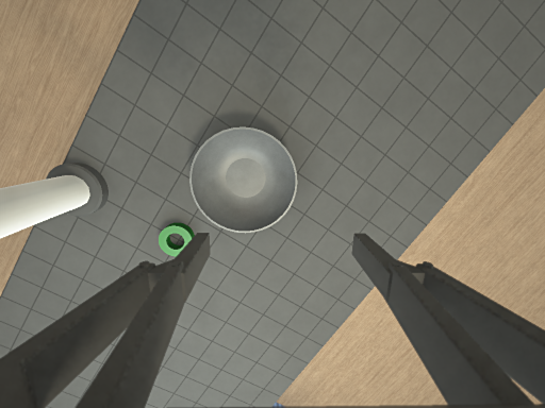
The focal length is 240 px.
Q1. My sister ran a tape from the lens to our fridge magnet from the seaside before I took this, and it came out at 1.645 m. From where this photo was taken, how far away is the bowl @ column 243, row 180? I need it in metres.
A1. ~0.425 m.

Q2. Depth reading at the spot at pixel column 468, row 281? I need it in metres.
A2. ~1.4 m.

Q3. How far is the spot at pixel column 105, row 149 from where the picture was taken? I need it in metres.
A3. ~0.403 m.

